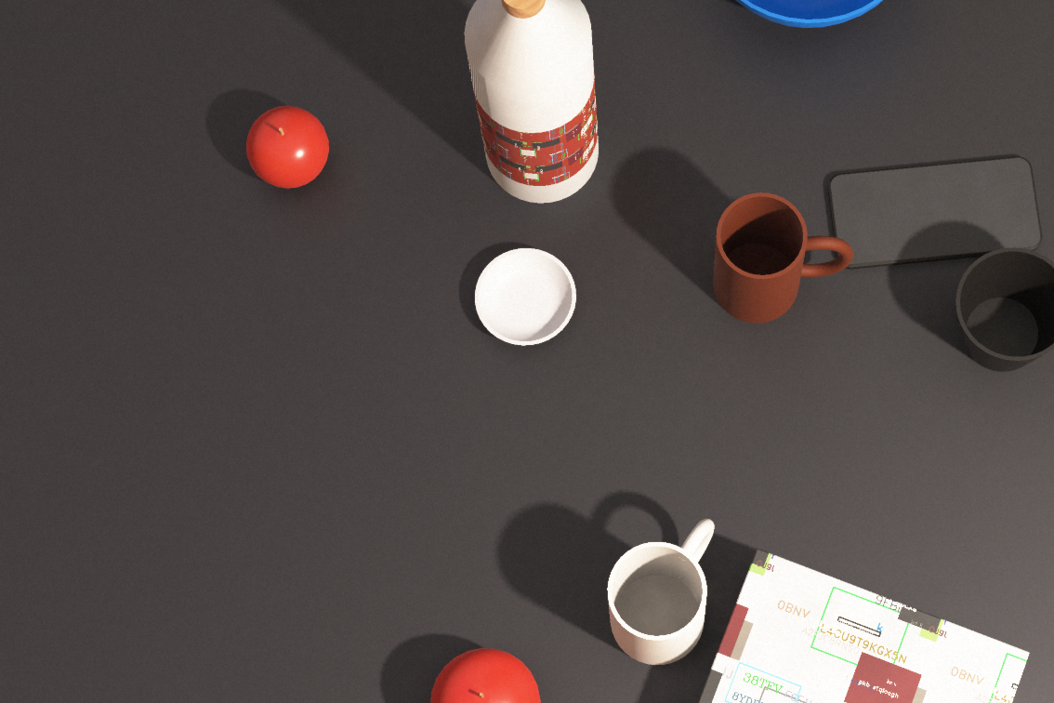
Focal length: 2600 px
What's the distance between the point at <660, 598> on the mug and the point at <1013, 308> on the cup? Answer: about 0.35 m
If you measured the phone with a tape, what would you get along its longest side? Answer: about 0.16 m
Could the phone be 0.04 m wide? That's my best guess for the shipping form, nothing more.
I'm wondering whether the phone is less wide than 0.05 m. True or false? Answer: false
